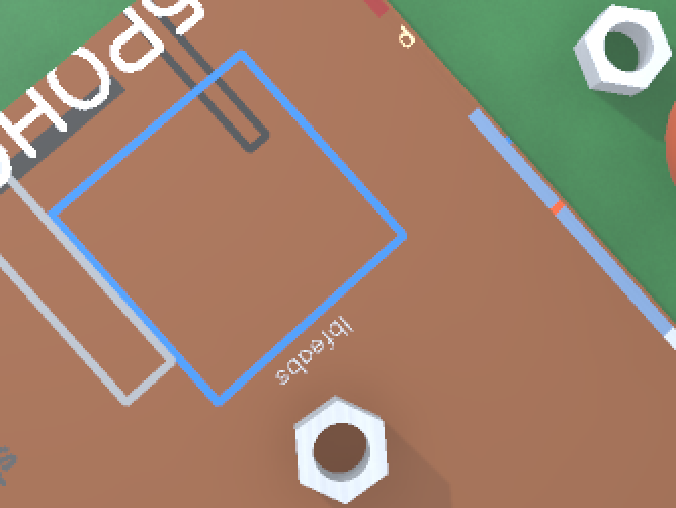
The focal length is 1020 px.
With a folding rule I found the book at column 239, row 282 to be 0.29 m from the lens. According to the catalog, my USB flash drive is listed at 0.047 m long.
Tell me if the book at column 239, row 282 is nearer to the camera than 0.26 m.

nope

